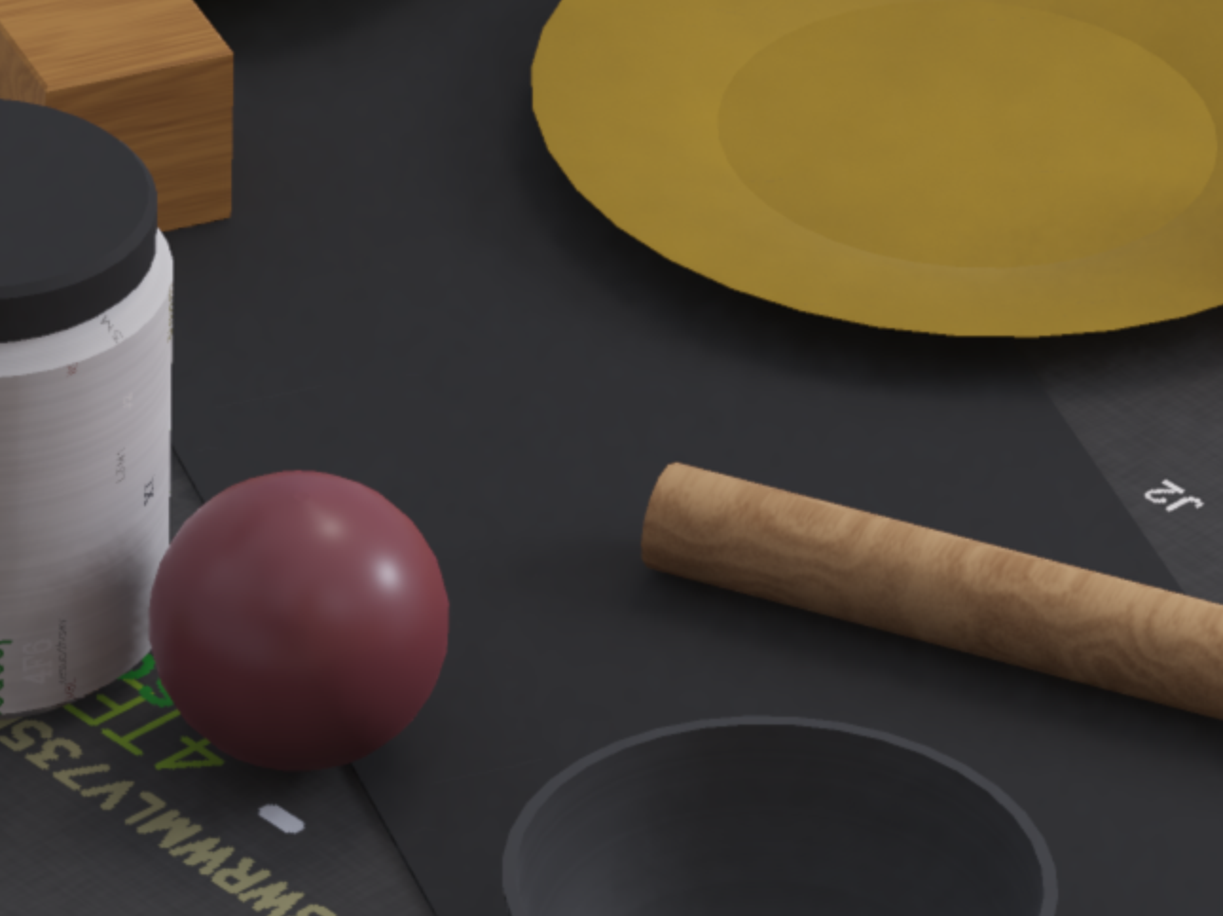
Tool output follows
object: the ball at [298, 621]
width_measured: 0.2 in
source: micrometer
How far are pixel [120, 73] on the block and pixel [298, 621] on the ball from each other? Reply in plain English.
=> roughly 0.8 ft
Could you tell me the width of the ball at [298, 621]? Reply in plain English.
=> 0.2 in can't be right. It looks like about 0.2 ft.
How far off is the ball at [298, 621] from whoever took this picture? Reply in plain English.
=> That's 7.4 ft.
